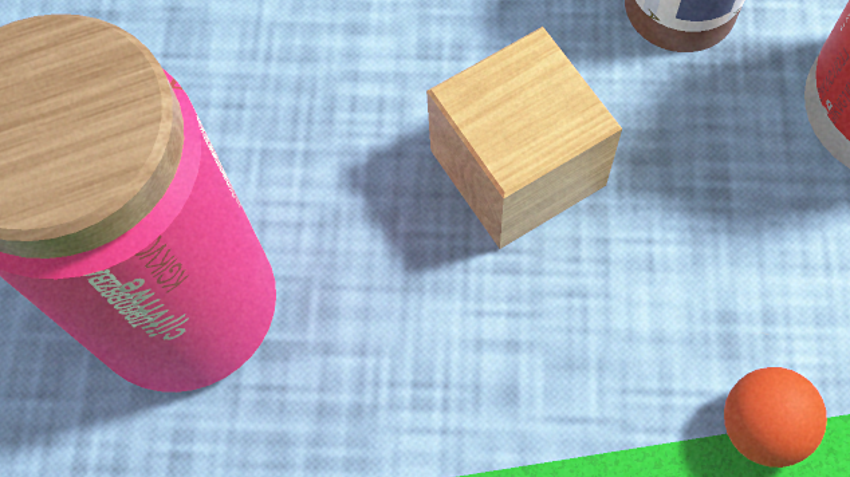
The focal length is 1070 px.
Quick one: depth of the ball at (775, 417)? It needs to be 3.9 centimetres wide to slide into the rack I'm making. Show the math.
True size: about 3.2 cm
Endpoints: (724, 417), (826, 417)
Apparent size = 826 - 724 = 102 px
Depth = focal length * true size / apparent size = 1070 * 3.2 / 102 = 33.6 cm
